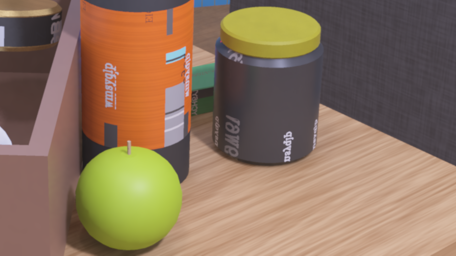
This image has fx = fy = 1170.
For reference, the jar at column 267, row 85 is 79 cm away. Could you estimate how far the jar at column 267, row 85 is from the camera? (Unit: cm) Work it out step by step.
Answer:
Distance from the camera = 79.0 cm, as given
Answer: 79.0 cm
